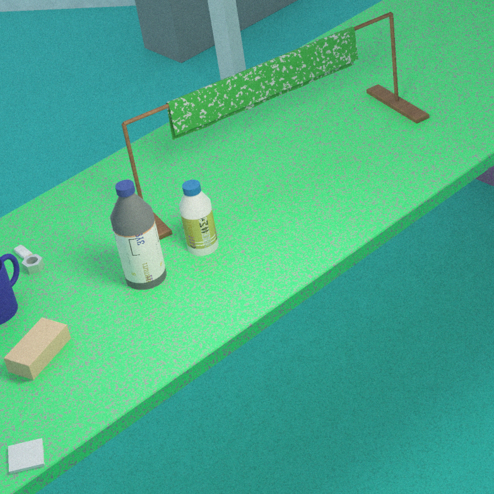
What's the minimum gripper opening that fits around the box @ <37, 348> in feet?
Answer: about 0.2 ft
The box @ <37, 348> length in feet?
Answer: about 0.3 ft
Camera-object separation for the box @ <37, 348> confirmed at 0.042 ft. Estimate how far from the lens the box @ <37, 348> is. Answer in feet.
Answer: It looks closer to 5.6 ft, so I'd double-check that 0.042 ft.
